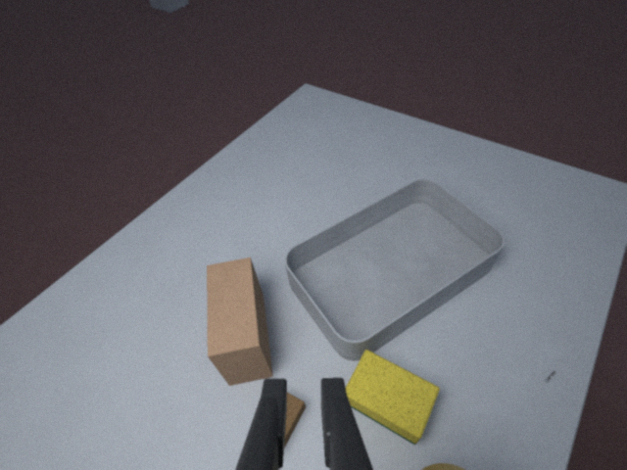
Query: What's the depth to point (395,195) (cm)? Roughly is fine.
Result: approximately 57 cm
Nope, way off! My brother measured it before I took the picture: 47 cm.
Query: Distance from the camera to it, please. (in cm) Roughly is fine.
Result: 47 cm
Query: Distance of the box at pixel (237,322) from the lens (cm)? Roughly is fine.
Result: approximately 33 cm
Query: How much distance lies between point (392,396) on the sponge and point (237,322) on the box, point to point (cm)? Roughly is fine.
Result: approximately 15 cm
